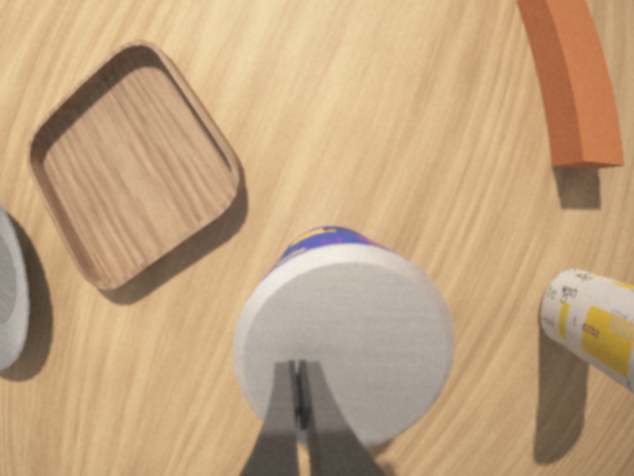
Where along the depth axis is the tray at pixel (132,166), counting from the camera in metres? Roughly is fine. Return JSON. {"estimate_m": 0.2}
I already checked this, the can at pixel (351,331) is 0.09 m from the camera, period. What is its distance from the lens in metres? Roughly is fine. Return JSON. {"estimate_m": 0.09}
